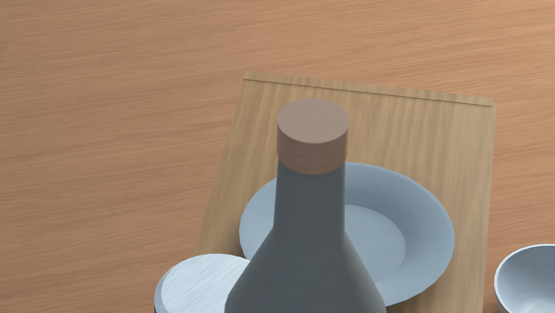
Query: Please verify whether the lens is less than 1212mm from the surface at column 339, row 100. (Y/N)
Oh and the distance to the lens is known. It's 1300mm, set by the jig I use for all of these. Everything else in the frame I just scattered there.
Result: N
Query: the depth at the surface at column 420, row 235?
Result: Around 1149mm
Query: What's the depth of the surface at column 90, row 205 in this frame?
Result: Around 2064mm
